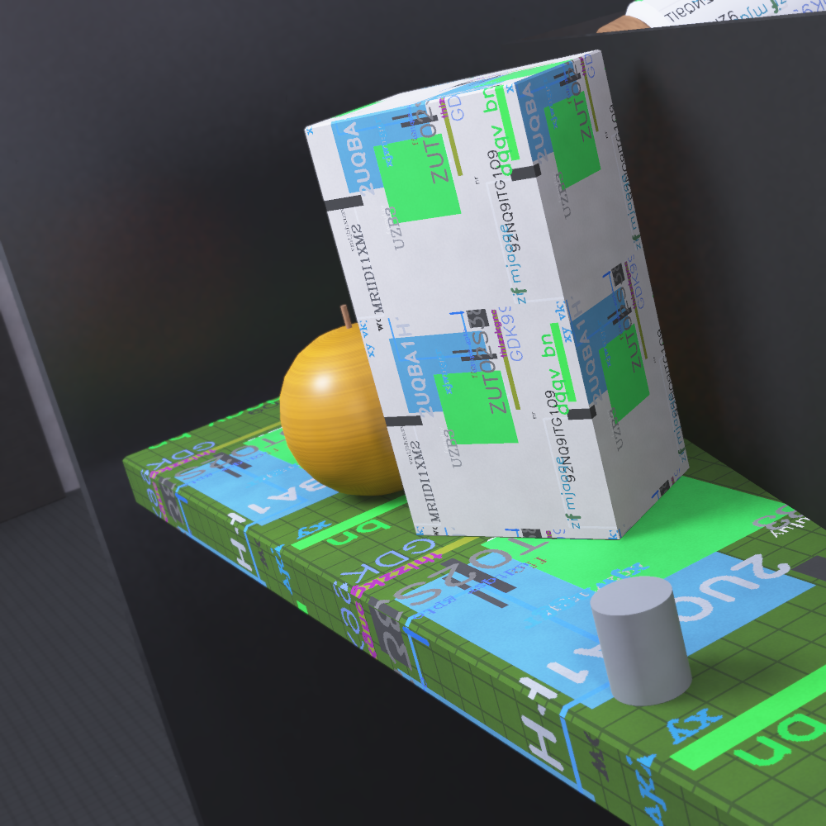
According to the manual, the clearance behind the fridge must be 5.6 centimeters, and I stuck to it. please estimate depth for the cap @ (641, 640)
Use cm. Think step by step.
Actual span ≈ 3.6 cm
Edge pixels: (627, 578), (655, 703)
Span in pixels = √((655 − 627)² + (703 − 578)²) = 128 px
Focal length ≈ 1360 px
Distance from the camera = focal length × actual span / span in pixels = 1360 × 3.6 / 128 = 38.2 cm
